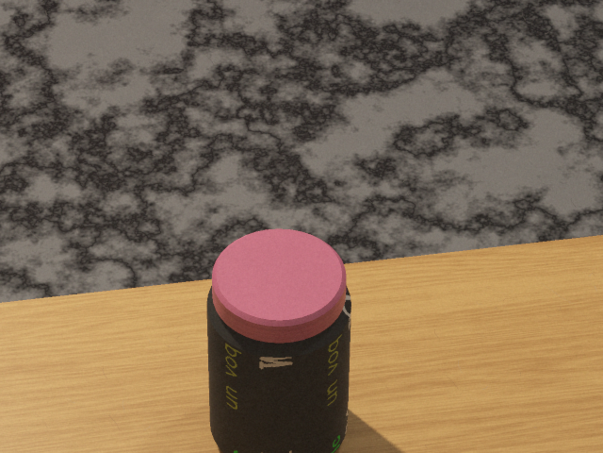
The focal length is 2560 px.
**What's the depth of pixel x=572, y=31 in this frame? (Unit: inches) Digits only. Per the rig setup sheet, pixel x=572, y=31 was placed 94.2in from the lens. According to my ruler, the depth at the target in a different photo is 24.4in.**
94.2

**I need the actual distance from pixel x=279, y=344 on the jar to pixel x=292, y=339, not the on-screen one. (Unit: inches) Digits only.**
0.3

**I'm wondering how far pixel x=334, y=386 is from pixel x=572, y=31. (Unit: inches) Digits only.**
49

